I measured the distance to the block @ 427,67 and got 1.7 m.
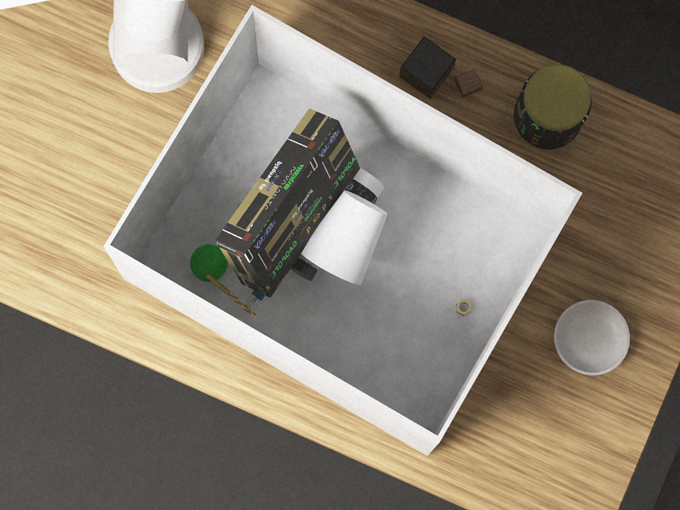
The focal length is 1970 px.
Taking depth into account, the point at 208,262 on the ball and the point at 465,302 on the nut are 0.22 m apart.
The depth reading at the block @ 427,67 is 1.7 m.
